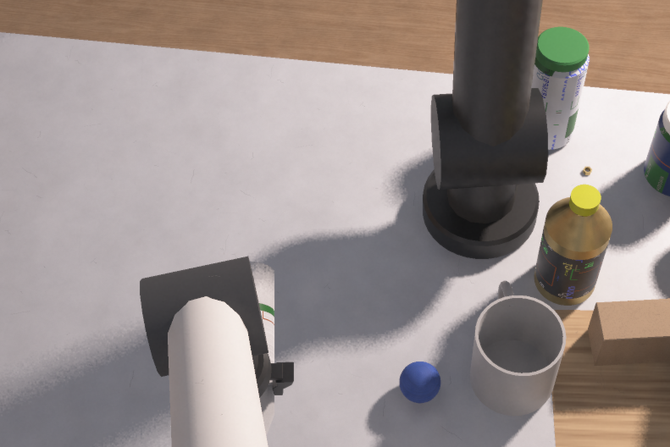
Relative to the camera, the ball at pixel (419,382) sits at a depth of 102 cm.
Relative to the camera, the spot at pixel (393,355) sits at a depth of 109 cm.
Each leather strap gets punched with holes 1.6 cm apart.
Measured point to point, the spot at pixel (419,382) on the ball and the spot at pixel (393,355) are 7 cm apart.
